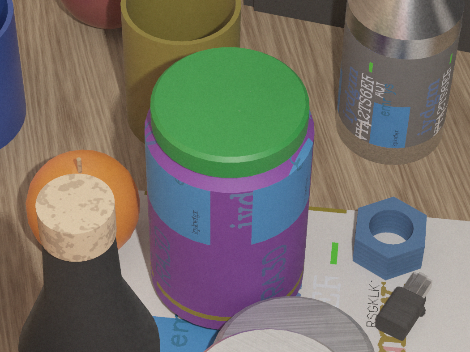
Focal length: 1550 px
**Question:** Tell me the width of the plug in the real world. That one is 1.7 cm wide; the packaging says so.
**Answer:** Based on your figure, 1.7 cm.

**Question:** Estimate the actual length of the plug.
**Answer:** 3.7 cm.

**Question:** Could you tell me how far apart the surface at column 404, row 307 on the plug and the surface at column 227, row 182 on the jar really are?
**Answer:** Straight line: 13.3 cm.

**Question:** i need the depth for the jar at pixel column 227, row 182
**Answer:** 67.1 cm from the camera.

